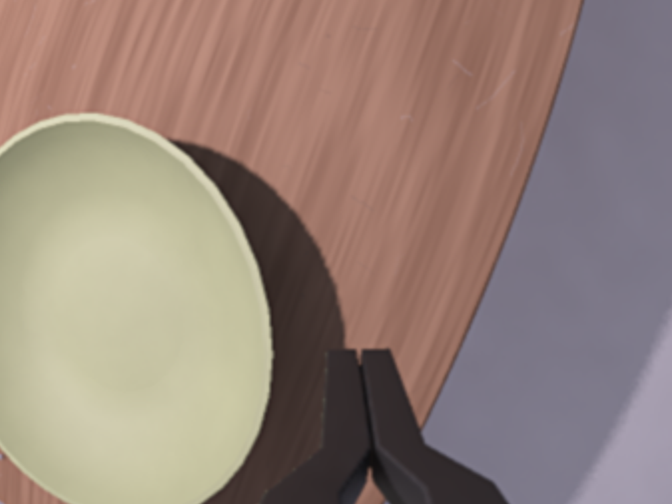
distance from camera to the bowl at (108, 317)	22.9 cm
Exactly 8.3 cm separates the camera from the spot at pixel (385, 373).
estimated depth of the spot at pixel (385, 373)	8.3 cm
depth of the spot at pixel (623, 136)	81.8 cm
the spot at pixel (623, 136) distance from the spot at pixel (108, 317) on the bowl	90.9 cm
